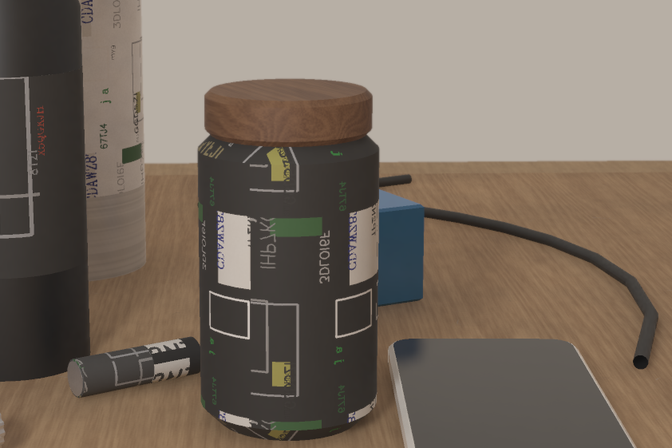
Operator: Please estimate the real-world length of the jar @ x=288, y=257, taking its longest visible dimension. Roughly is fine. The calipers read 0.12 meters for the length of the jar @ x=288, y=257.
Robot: From what you told me, 0.12 meters.
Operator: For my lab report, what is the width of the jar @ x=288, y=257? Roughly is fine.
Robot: 0.06 meters wide.
